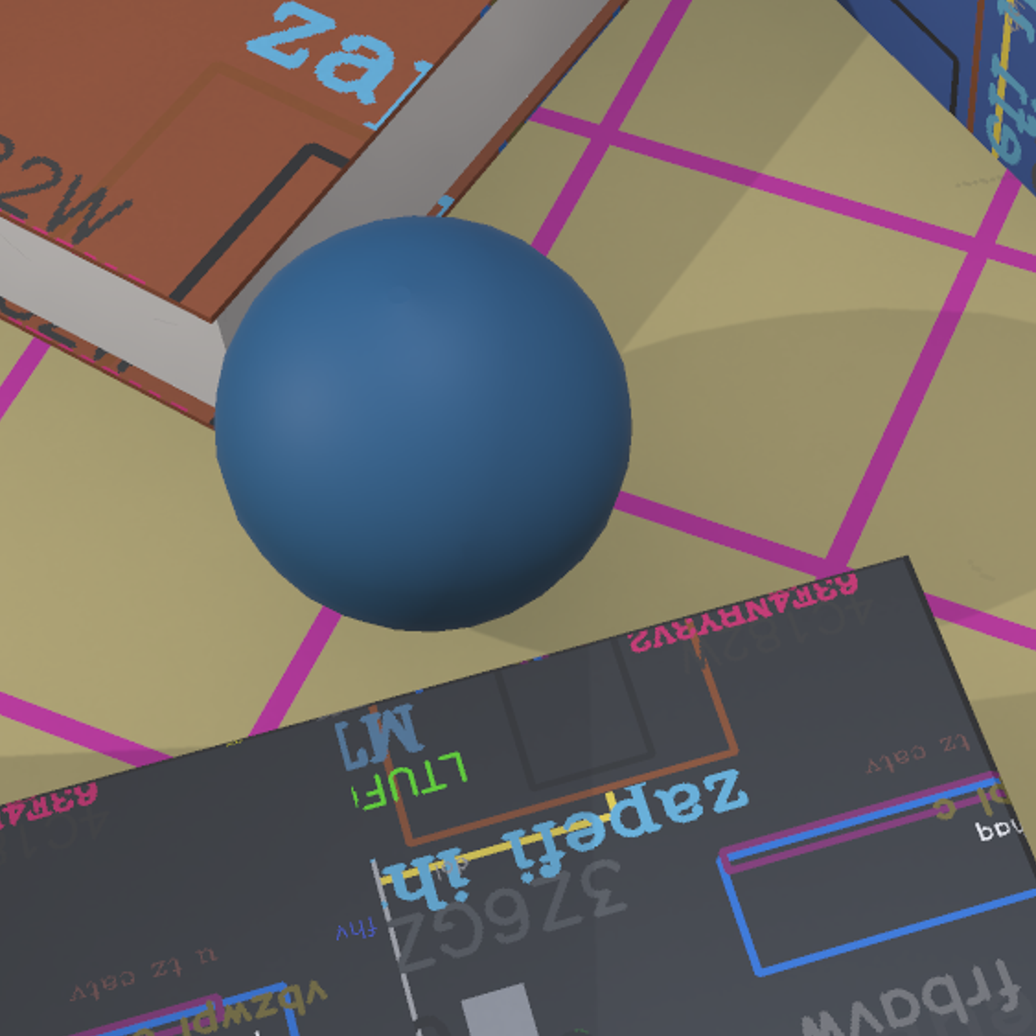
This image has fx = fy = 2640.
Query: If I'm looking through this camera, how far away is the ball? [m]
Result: 0.234 meters
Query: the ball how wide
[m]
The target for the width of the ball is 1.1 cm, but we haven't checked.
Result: 0.038 meters
